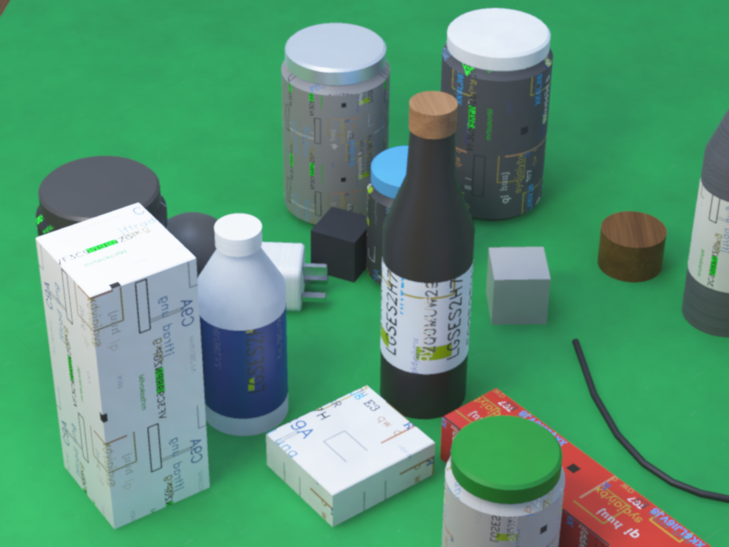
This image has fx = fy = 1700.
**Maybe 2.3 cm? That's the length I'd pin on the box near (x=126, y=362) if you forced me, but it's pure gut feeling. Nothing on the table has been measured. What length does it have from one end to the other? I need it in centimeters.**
roughly 19.7 cm

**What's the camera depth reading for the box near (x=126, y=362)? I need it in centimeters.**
roughly 100.7 cm

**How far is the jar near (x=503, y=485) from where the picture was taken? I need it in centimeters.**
roughly 97 cm

